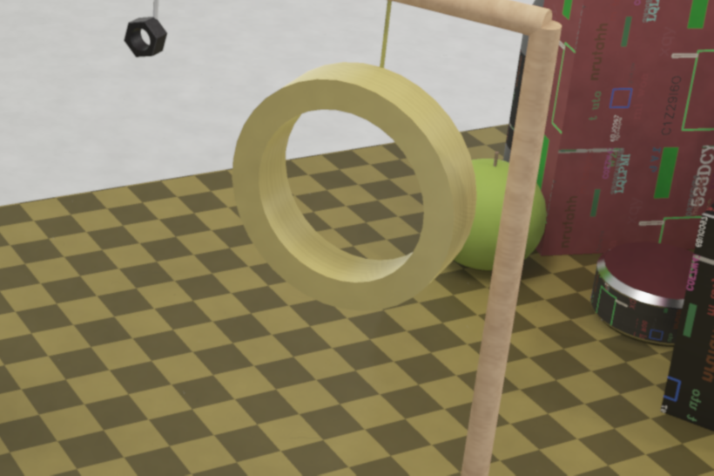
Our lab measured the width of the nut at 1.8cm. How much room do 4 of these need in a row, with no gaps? 7.2cm
